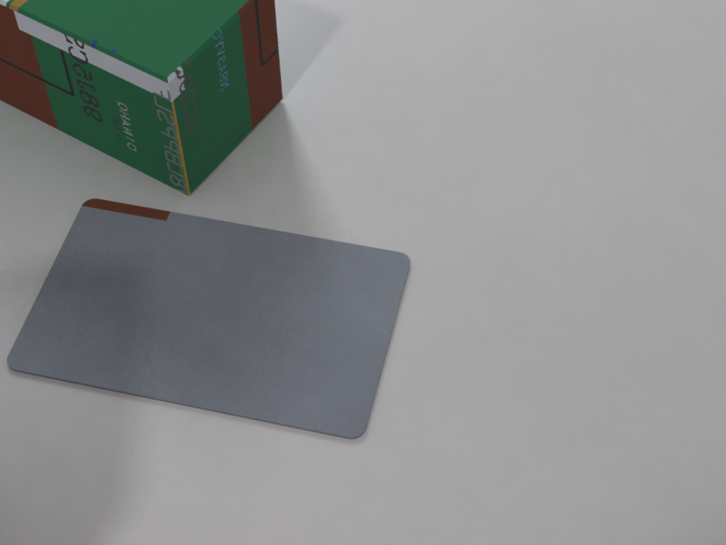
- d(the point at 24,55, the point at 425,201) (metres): 0.109
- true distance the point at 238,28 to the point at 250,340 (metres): 0.077
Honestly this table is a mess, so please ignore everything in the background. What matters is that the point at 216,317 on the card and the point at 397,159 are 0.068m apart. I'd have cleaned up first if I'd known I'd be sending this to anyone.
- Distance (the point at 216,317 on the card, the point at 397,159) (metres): 0.068
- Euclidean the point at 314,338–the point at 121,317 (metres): 0.047
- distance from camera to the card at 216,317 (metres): 0.295
